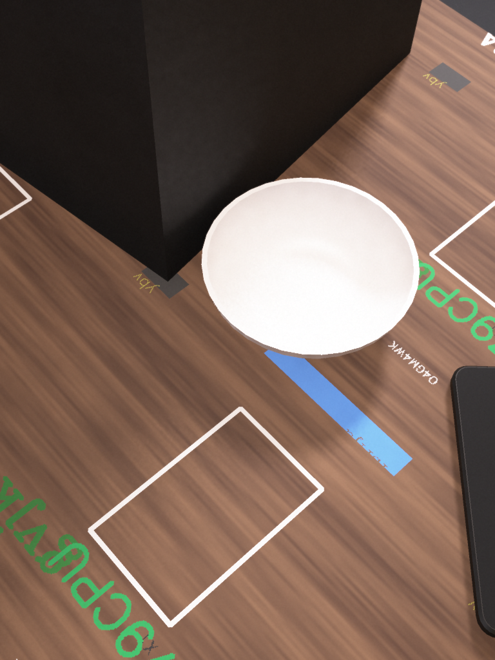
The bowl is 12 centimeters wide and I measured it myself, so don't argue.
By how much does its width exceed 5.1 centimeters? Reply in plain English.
That would be 6.9 centimeters.
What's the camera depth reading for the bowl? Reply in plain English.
The depth is 52.7 centimeters.
